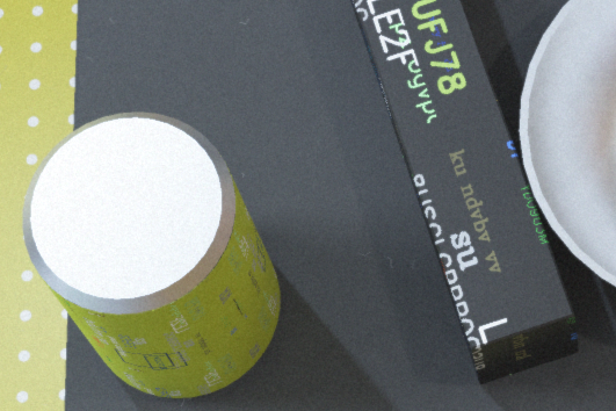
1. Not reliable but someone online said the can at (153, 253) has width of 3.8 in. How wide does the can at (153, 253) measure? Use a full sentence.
Measured across, the can at (153, 253) comes to 2.8 in.
